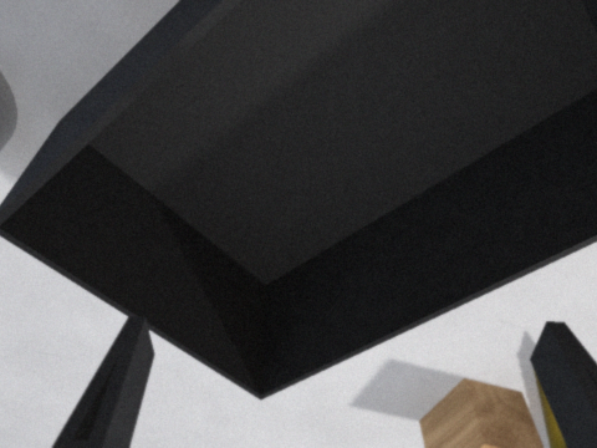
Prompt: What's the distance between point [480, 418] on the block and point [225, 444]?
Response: ~0.164 metres

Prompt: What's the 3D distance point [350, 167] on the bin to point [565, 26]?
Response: ~0.082 metres

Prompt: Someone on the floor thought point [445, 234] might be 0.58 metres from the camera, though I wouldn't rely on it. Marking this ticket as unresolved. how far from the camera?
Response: ~0.181 metres

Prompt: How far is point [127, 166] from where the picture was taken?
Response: ~0.193 metres

